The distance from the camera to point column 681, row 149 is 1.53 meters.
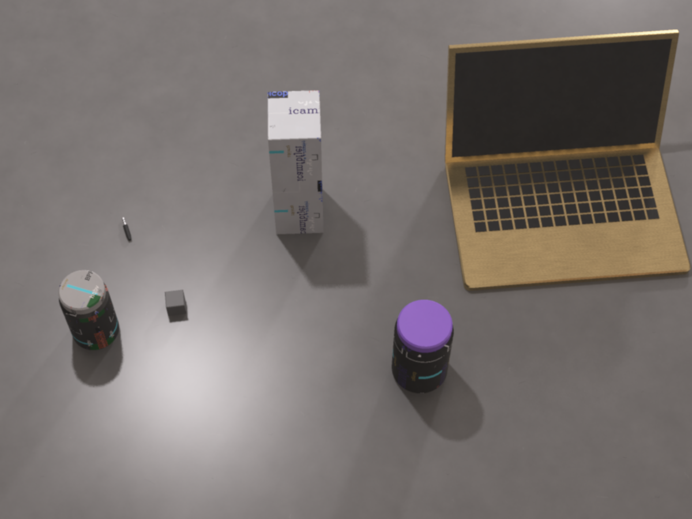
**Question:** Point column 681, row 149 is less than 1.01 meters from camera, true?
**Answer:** no

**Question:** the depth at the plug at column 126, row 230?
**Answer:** 1.46 meters

